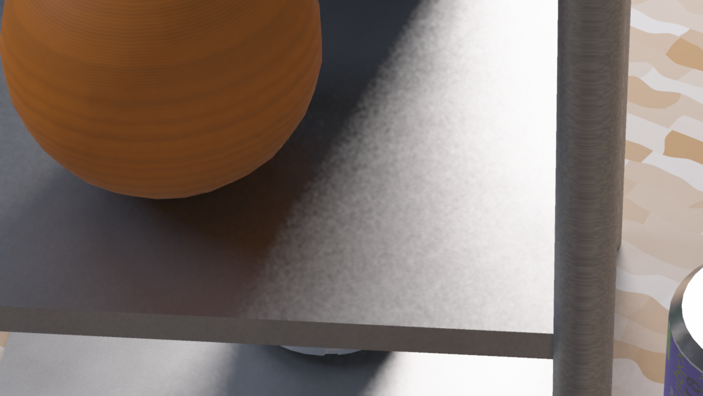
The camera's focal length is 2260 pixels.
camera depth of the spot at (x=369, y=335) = 55.2cm
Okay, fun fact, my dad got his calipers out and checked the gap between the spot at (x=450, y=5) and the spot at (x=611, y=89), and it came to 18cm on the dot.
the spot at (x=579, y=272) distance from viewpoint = 56.9cm
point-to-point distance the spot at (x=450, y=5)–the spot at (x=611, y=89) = 18cm
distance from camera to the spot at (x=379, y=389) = 93.8cm
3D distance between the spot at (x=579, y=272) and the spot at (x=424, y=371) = 37.9cm
